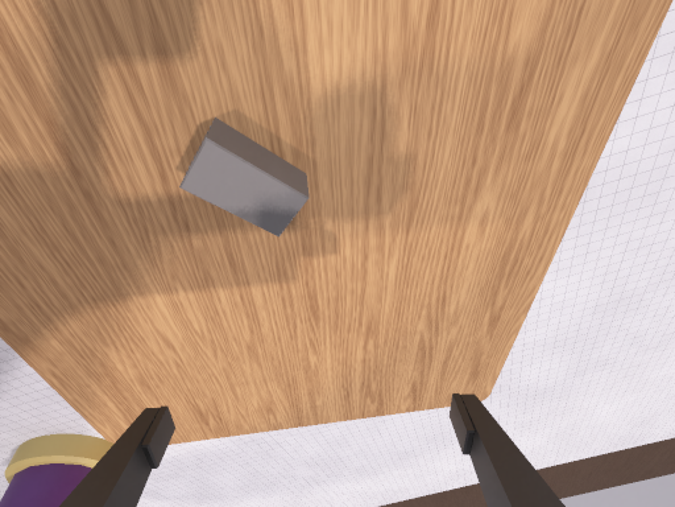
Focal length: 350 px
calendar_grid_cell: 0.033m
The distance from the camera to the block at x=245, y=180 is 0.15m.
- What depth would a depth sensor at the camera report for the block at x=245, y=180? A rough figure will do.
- The camera sees the block at x=245, y=180 at a depth of 0.15m.
